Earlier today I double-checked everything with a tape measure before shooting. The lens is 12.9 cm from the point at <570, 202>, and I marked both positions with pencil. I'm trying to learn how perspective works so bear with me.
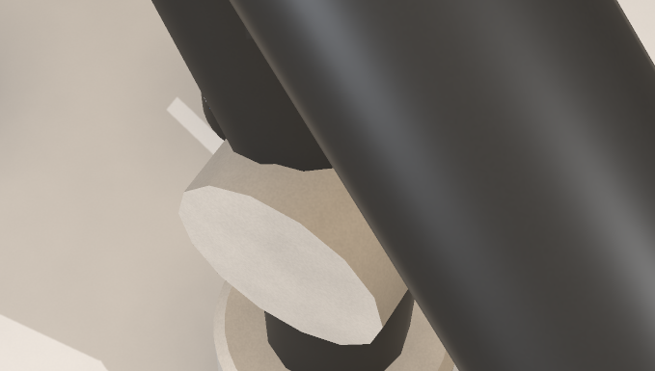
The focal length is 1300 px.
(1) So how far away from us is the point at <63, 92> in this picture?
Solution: Approximately 38.9 cm
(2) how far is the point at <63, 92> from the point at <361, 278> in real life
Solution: Approximately 18 cm
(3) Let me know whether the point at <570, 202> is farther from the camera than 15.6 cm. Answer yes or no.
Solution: No
